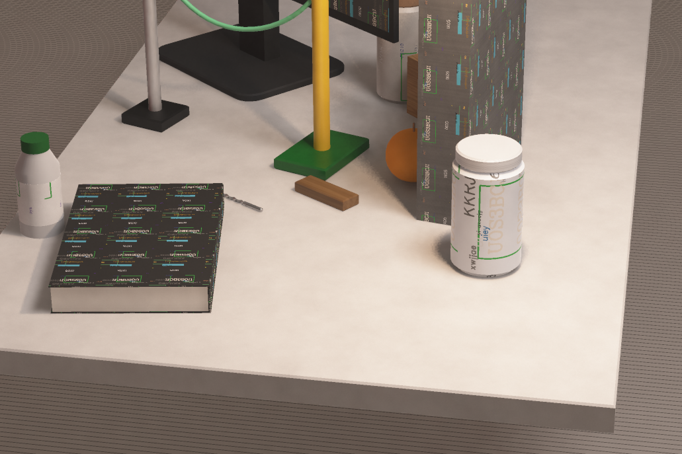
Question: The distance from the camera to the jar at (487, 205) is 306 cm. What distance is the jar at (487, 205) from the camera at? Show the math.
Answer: Depth = 306.0 cm (given)
So the depth is 306.0 cm.
